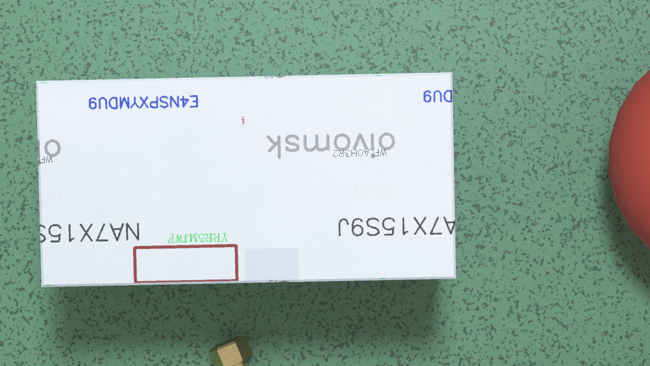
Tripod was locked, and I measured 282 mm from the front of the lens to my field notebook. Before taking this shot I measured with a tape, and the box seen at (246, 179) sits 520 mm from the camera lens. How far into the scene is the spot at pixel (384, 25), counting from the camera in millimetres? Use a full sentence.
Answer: The spot at pixel (384, 25) sits 597 millimetres from the camera.
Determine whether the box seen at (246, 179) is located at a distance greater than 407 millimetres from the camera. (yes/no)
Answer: yes
